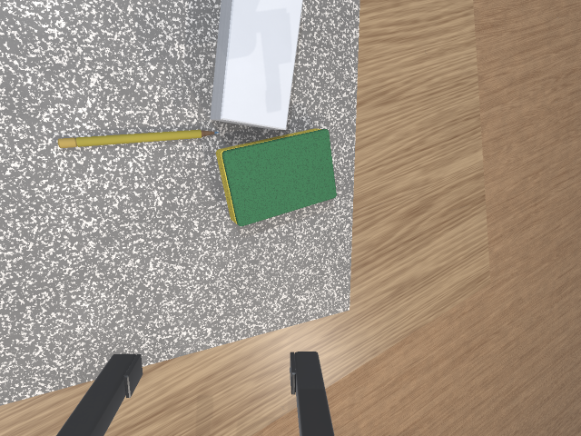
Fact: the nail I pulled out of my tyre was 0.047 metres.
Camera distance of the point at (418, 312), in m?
about 0.518 metres
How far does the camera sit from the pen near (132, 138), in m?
about 0.301 metres
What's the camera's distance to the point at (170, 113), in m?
about 0.316 metres
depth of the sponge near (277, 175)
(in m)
about 0.345 metres
